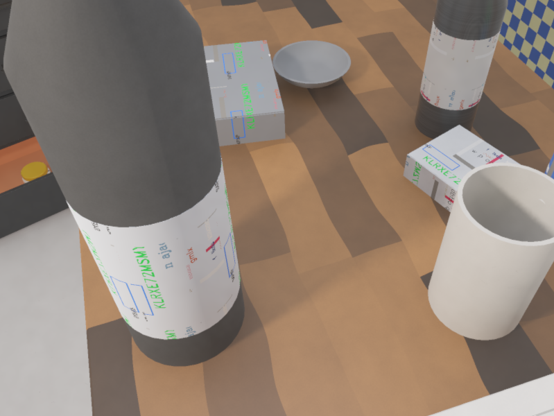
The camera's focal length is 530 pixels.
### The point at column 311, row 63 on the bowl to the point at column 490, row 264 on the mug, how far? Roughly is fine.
roughly 39 centimeters

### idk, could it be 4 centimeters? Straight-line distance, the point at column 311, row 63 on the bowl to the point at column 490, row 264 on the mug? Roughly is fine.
Straight line: 39 centimeters.

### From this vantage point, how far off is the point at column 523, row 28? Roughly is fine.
Around 163 centimeters.

